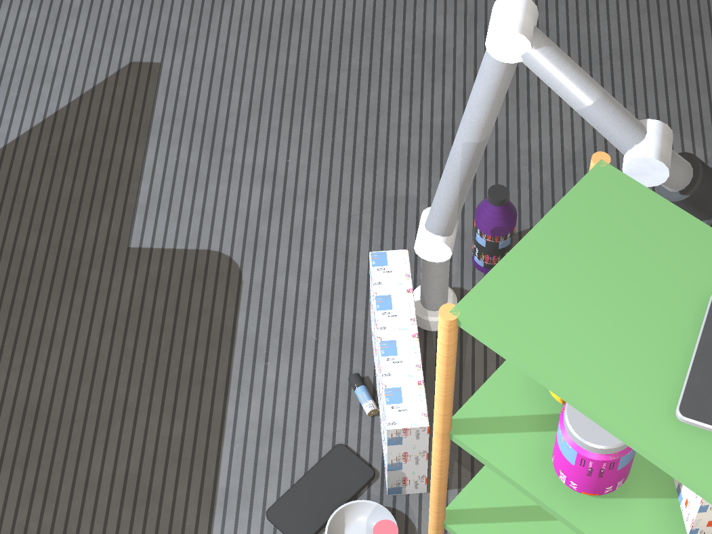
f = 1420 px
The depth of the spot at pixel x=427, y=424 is 1.78 m.
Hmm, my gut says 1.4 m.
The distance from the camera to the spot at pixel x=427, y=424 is 1.78 m.
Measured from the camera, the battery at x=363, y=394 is 2 m away.
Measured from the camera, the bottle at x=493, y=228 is 2.04 m away.
